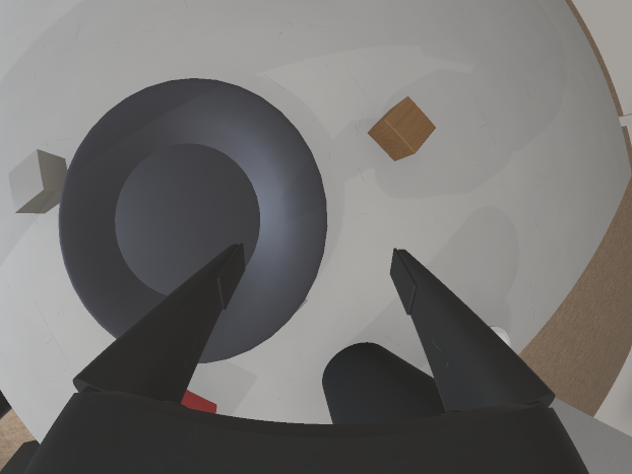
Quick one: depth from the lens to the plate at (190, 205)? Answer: ~14.5 cm
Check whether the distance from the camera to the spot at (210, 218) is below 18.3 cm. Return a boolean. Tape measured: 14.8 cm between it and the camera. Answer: true
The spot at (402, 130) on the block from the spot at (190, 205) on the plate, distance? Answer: ~13 cm
